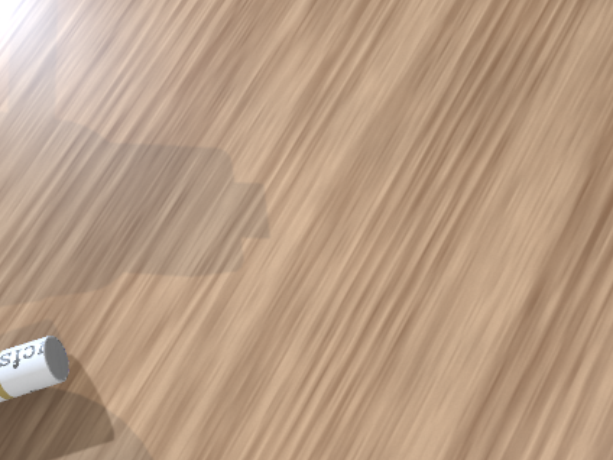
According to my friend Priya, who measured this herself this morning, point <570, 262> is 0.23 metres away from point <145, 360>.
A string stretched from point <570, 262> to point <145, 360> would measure 0.23 metres.
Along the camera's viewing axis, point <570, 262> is 0.344 metres out.
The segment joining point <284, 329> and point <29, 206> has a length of 0.169 metres.
